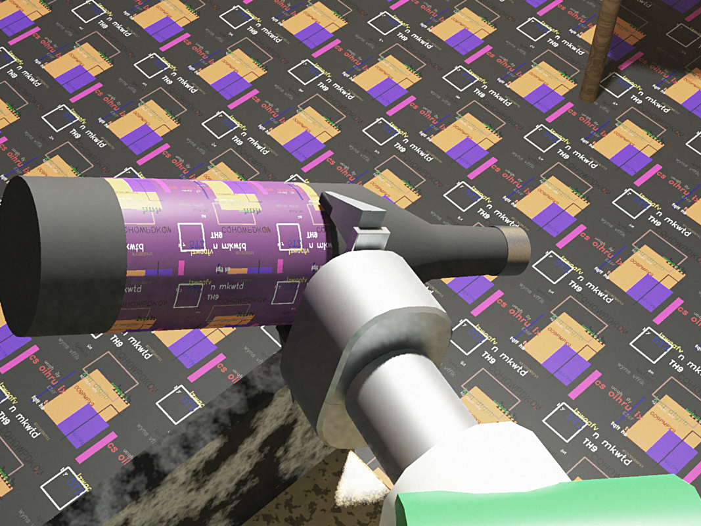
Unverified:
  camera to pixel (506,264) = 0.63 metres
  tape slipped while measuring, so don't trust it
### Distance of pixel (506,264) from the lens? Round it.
Estimated at 0.69 metres.

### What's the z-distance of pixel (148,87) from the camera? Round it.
Estimated at 1.9 metres.

